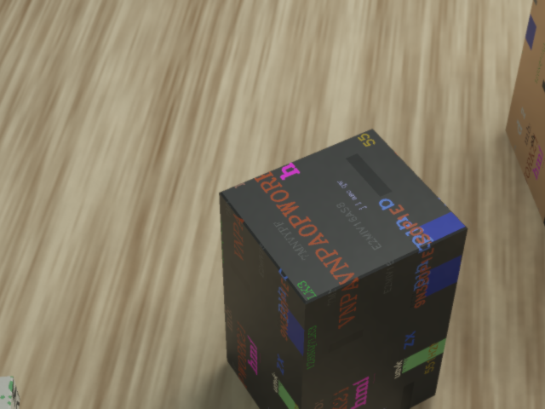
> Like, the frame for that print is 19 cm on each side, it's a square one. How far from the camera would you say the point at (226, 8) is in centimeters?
72.8 cm
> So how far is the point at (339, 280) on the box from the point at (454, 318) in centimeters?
15.4 cm
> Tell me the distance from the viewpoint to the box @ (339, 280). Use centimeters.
41.9 cm
